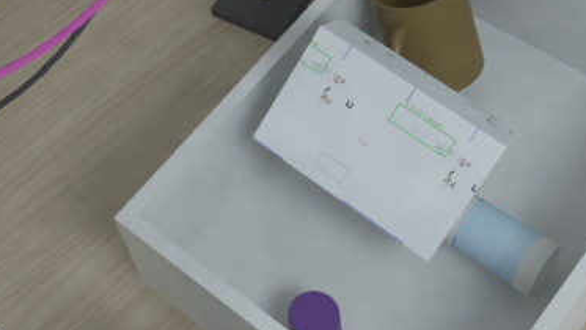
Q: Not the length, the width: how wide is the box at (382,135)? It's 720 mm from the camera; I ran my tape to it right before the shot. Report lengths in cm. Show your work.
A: Distance = 72.0 cm (given)
Edge pixels: (291, 75), (472, 196)
Apparent size = √((472 − 291)² + (196 − 75)²) = 218 px
Focal length ≈ 1130 px
True size = distance × apparent size ÷ focal length = 72.0 × 218 ÷ 1130 = 13.9 cm
